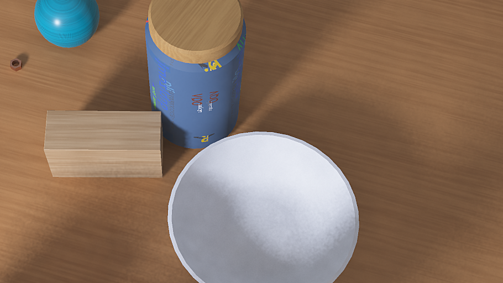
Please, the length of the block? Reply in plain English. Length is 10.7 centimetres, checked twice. The longest visible dimension of the block is 10.7 centimetres.
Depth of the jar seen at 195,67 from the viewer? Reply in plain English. The distance between the lens and the jar seen at 195,67 is 70.9 centimetres.
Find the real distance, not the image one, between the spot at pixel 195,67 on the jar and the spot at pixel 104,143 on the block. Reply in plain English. In the real scene, the spot at pixel 195,67 on the jar and the spot at pixel 104,143 on the block are separated by 12.3 centimetres, point to point.
